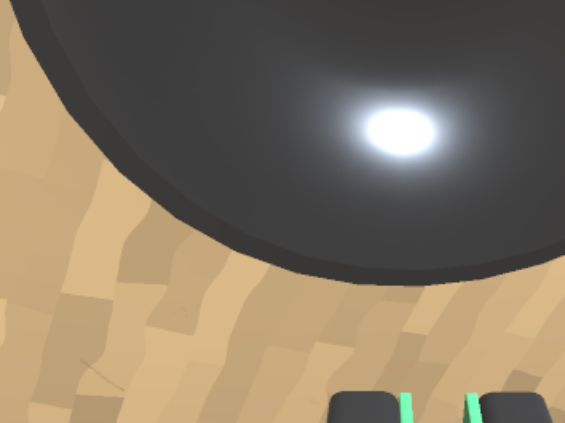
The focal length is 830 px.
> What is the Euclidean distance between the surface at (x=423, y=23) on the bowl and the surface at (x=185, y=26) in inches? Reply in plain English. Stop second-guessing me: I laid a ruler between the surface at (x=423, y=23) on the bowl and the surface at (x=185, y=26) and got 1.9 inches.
1.9 inches
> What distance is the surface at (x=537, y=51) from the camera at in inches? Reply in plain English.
The depth is 6.5 inches.
